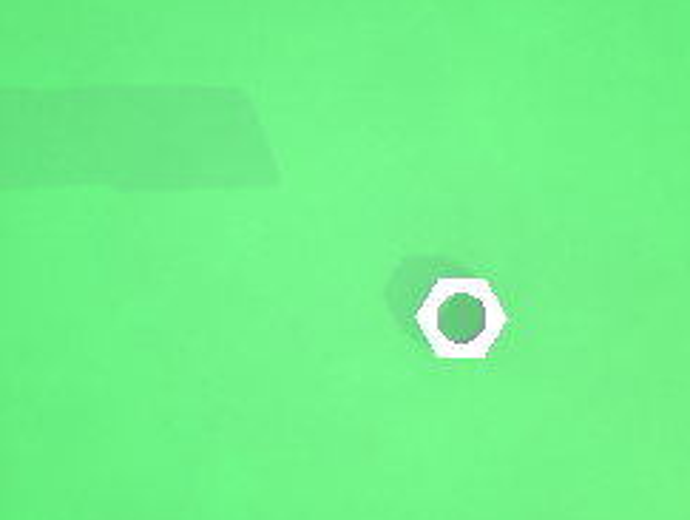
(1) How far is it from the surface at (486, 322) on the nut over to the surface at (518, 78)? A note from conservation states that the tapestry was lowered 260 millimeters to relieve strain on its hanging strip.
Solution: roughly 41 millimeters
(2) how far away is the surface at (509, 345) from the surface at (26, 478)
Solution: About 85 millimeters apart.
